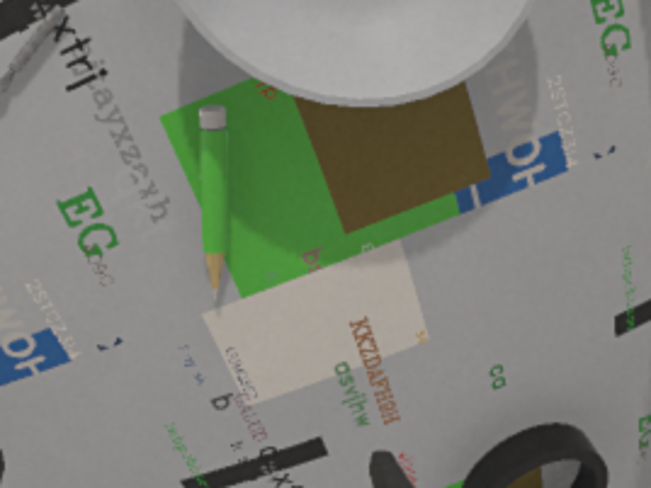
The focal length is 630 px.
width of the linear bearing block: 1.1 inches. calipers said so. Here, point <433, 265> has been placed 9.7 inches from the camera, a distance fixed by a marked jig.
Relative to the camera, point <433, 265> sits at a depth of 9.7 inches.
